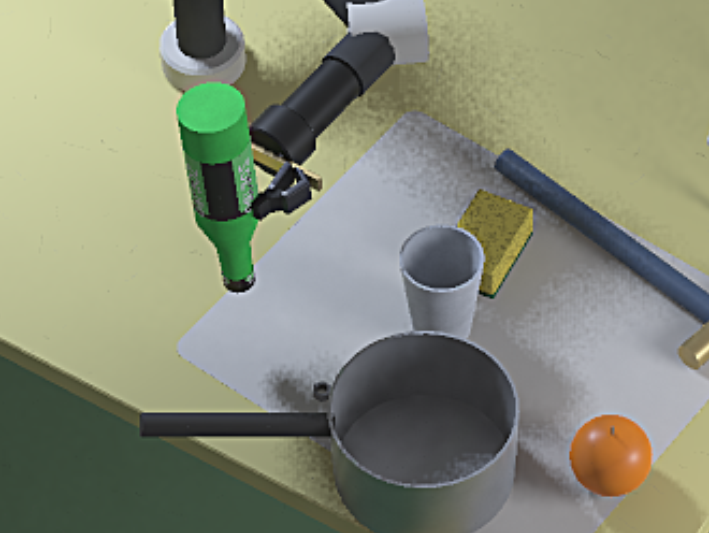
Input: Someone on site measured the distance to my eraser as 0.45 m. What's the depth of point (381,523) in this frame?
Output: ~2.9 m
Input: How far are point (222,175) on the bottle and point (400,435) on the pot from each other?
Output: ~0.31 m
